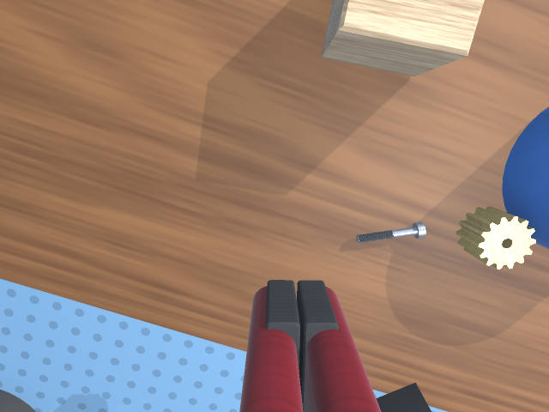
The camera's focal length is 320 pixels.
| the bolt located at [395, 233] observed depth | 7.3 inches |
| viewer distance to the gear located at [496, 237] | 6.6 inches |
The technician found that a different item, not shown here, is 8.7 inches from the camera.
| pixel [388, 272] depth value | 7.8 inches |
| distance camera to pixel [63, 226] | 7.6 inches |
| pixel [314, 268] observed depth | 7.8 inches |
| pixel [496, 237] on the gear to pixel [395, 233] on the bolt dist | 2 inches |
